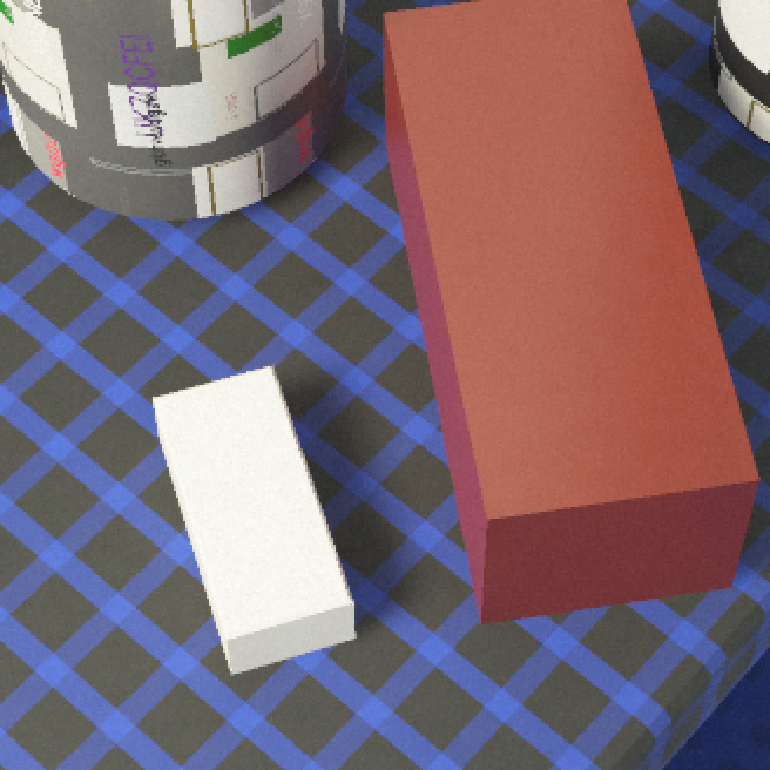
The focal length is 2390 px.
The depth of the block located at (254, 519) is 44 cm.
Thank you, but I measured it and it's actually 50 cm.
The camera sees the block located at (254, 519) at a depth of 50 cm.
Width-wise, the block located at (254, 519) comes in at 3 cm.
